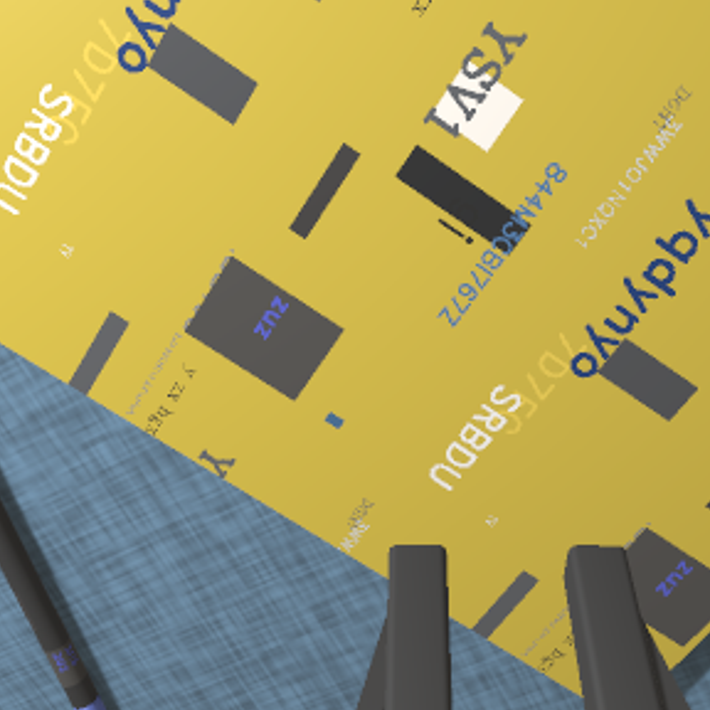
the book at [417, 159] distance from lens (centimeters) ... 20
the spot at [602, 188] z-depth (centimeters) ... 19.7
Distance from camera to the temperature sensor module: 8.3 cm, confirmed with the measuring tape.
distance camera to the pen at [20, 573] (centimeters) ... 25.7
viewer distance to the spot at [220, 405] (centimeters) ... 22.8
